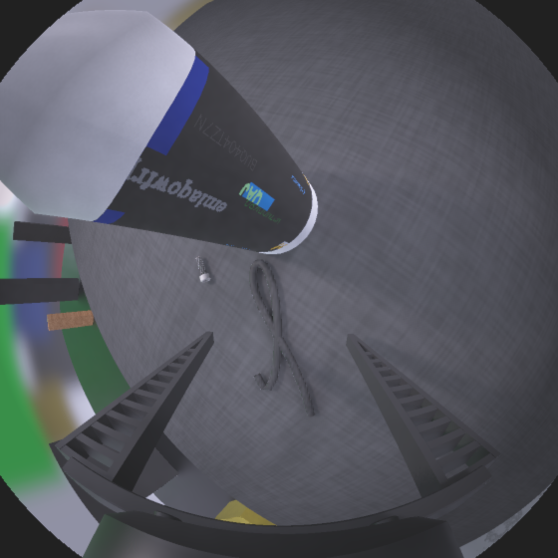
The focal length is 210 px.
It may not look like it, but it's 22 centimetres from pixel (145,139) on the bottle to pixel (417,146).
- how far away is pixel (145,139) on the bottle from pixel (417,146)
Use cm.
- 22 centimetres.
